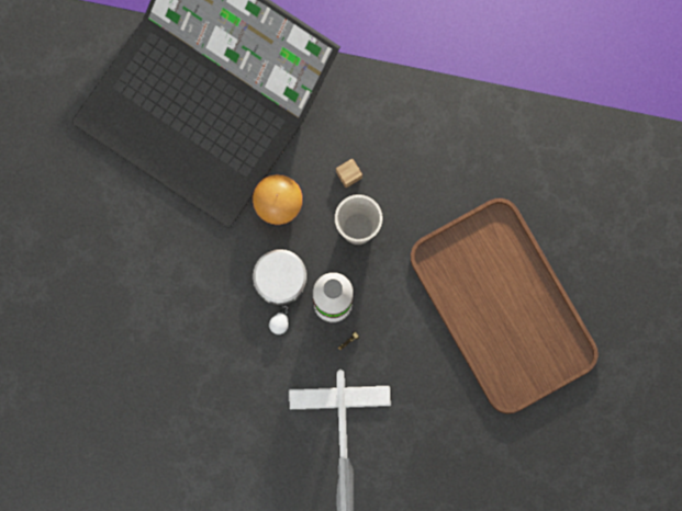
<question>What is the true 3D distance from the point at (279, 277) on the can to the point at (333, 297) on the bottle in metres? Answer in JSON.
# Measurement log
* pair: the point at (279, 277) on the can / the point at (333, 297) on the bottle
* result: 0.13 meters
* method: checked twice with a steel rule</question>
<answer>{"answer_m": 0.13}</answer>
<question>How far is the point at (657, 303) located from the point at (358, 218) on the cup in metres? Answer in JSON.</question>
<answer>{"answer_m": 0.39}</answer>
